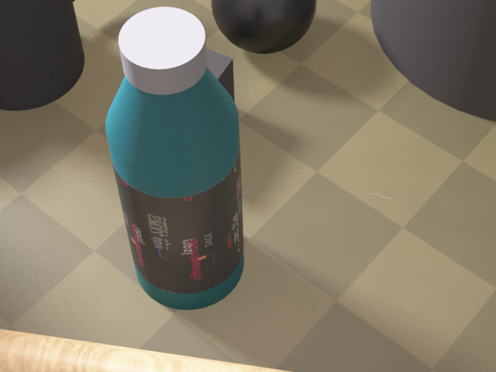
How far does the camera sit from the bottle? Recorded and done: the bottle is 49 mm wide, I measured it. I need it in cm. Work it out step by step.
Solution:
True size = 4.9 cm (as stated)
Edges: (114, 171), (239, 145)
Size in the image = sqrt((239 - 114)^2 + (171 - 145)^2) = 128 px
Focal length ≈ 960 px
Distance from the camera = focal length * true size / size in the image = 960 * 4.9 / 128 = 36.8 cm
